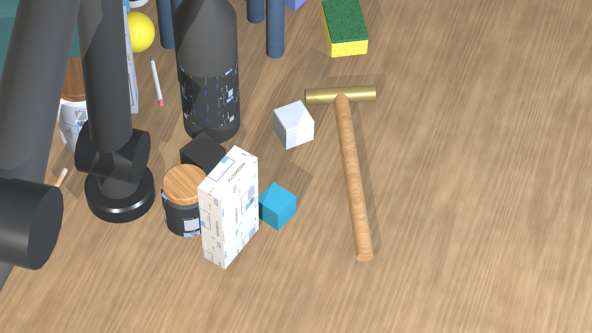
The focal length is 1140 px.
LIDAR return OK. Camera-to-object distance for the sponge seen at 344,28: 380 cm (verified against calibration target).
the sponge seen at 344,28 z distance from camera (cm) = 380
